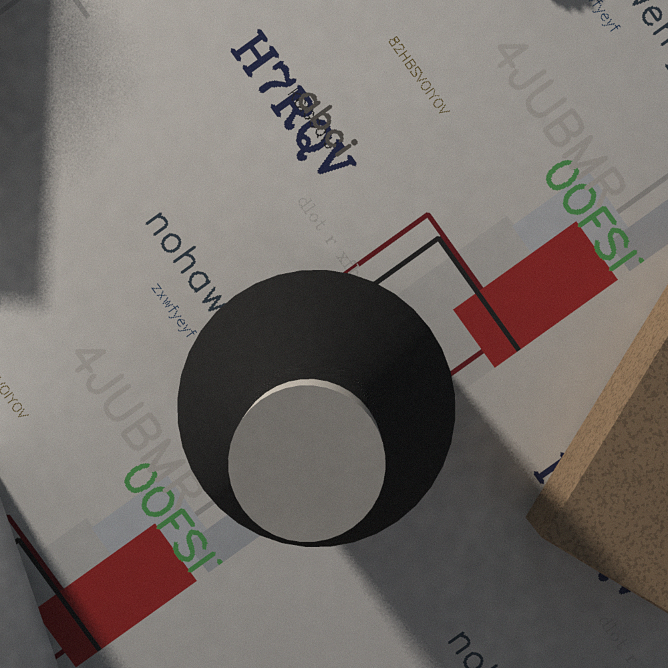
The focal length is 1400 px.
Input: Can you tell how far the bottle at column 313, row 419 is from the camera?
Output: 26.6 cm
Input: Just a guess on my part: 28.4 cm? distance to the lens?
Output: 26.6 cm
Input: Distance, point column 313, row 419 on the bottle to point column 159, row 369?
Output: 30.9 cm
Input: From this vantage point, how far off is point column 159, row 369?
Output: 56.7 cm
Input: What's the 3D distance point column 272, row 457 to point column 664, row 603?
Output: 30 cm
